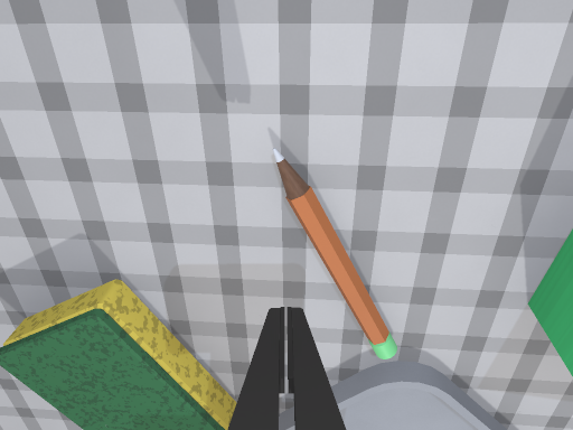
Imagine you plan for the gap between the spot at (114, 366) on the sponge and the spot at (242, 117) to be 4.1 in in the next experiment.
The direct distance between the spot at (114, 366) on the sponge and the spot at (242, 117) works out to 5.1 in.
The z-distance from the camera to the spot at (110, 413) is 7.9 in.
